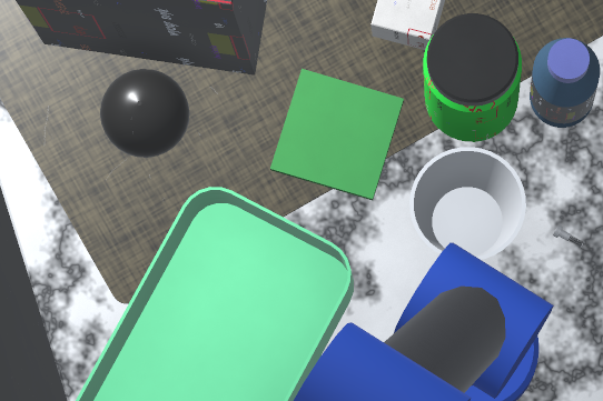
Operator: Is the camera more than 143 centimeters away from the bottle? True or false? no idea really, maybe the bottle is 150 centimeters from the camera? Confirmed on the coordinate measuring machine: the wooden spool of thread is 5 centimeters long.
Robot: true
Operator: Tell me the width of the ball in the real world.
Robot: about 6 centimeters
